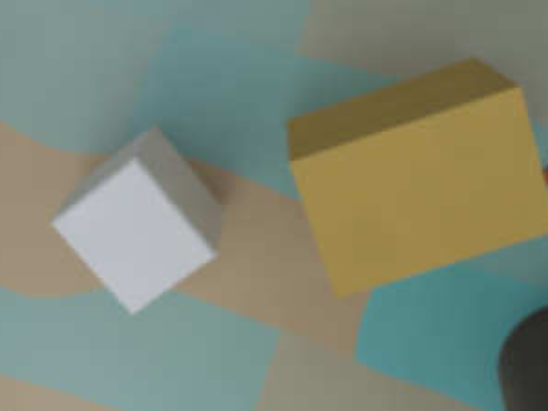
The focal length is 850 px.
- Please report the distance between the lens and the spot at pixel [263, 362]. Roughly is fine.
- 0.33 m.
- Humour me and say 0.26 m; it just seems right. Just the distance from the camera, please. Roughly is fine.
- It's about 0.33 m away.
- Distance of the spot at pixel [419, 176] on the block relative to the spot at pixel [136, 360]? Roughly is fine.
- About 0.14 m apart.
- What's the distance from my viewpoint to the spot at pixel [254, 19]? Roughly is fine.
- 0.29 m from the camera.
